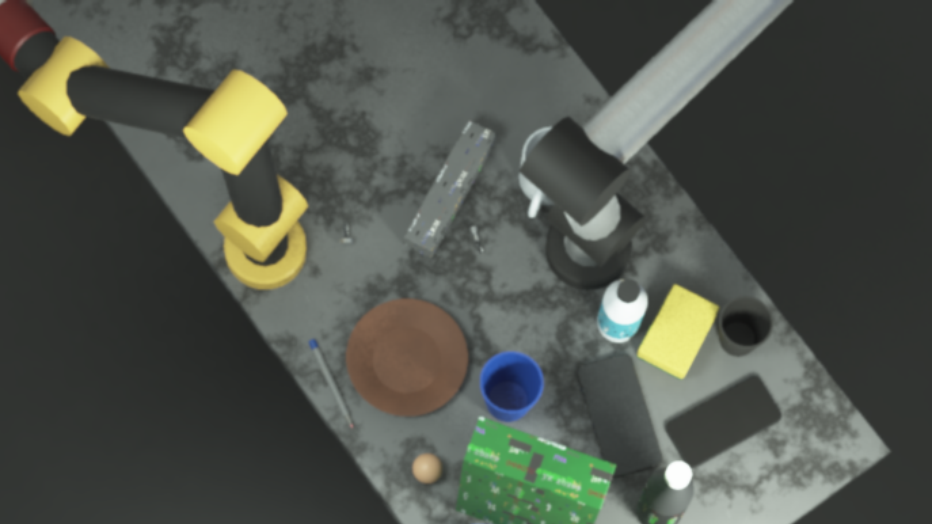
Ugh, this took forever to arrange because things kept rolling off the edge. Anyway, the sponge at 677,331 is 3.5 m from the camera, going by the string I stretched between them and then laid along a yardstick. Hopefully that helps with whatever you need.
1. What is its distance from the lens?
3.5 m
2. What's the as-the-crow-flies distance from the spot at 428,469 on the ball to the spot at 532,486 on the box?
approx. 0.3 m
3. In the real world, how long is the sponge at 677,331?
approx. 0.11 m
